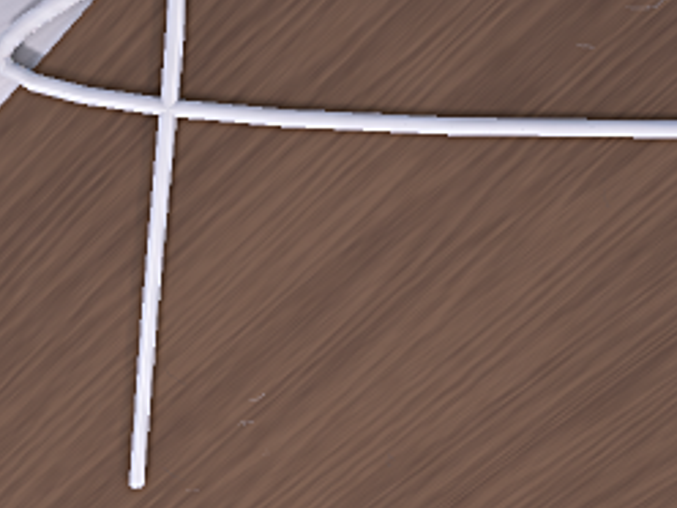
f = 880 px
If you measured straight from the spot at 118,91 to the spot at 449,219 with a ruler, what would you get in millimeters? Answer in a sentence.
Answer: Between the spot at 118,91 and the spot at 449,219, the distance is 124 millimetres.
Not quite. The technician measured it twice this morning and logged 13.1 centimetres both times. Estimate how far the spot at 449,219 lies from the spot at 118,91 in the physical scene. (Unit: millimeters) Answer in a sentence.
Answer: A straight line from the spot at 118,91 to the spot at 449,219 would be 131 millimetres long.
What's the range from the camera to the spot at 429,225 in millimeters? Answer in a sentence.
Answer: In camera coordinates, the spot at 429,225 has a depth of 344 millimetres.
